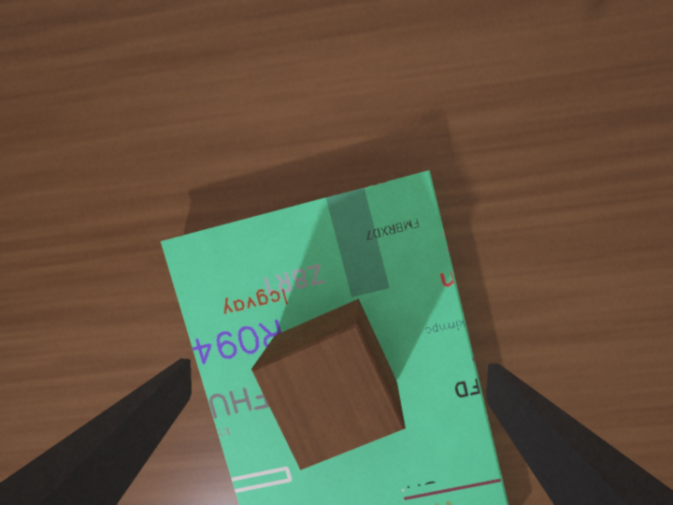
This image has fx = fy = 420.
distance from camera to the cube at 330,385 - 15 cm
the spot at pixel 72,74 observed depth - 21 cm
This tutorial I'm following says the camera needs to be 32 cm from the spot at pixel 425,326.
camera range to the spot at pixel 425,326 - 19 cm
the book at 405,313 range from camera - 19 cm
